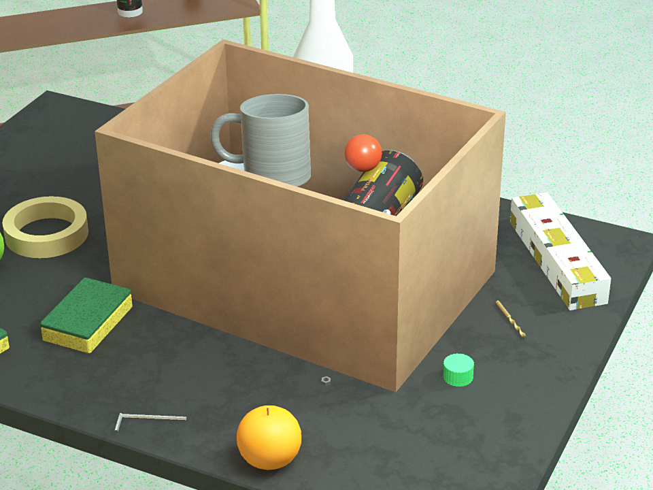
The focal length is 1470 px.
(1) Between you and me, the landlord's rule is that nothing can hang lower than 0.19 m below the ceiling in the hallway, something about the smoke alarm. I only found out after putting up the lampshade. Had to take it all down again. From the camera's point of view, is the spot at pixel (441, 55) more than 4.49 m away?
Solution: No
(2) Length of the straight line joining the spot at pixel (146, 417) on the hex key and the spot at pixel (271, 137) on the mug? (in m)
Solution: About 0.33 m
